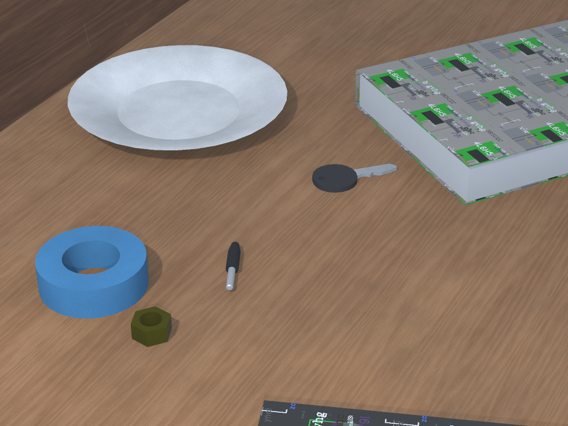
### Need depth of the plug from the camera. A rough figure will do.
Approx. 74 cm

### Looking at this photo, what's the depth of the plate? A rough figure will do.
Approx. 91 cm

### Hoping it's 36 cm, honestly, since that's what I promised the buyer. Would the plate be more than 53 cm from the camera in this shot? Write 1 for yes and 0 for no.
1

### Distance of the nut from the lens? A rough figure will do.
Approx. 69 cm

